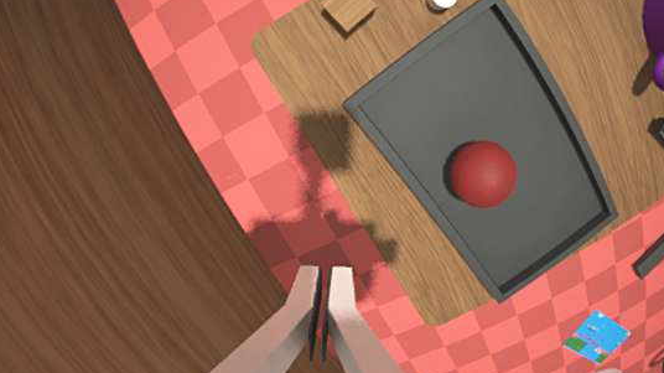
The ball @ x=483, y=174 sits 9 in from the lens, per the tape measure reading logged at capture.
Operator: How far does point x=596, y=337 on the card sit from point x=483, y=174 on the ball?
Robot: Around 11 in
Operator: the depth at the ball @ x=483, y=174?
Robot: 9 in
